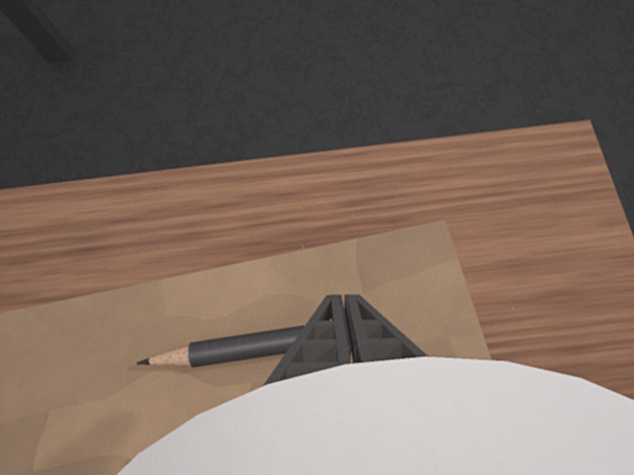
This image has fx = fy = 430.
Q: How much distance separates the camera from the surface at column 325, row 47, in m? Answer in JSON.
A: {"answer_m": 1.266}
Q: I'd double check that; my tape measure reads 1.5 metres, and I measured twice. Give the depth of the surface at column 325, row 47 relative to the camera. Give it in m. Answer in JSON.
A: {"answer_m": 1.5}
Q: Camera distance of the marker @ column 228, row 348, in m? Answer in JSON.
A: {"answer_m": 0.29}
